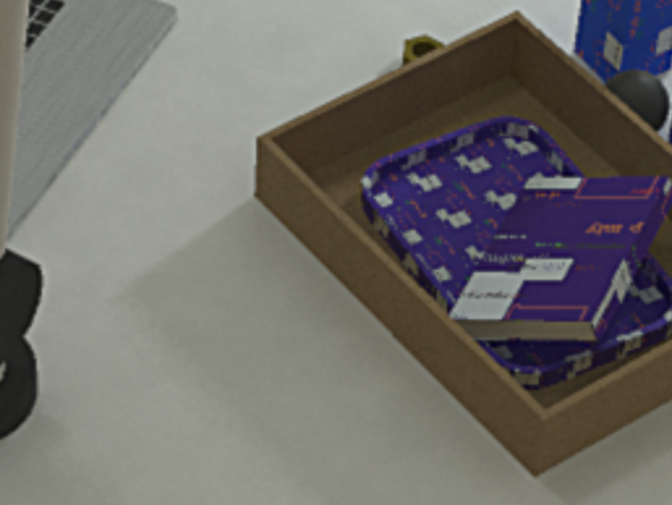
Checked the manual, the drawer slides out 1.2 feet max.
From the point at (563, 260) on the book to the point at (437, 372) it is 0.5 feet.
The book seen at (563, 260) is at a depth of 8.4 feet.
